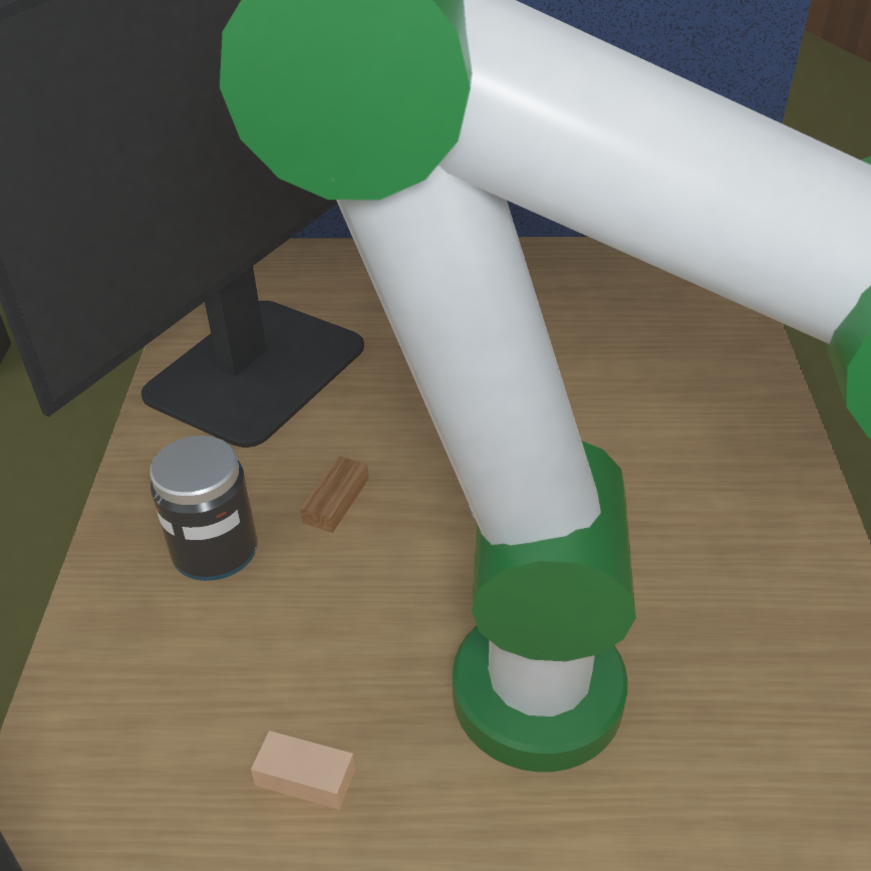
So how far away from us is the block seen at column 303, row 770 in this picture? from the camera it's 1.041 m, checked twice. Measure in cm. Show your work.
Distance from the camera ≈ 104.1 cm (given)
There's nothing to calculate: the depth is 104.1 cm.
